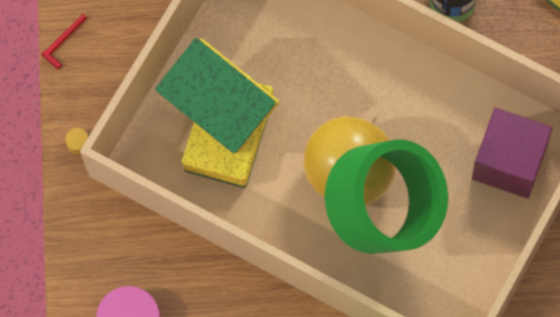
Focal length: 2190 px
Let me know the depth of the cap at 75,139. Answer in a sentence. I'd say 1.95 m.
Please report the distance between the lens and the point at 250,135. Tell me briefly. Looks like 1.89 m.
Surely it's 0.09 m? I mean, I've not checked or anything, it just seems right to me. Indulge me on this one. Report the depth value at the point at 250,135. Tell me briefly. Maybe 1.89 m.
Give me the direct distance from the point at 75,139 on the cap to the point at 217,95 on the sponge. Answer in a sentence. It comes to 0.15 m.
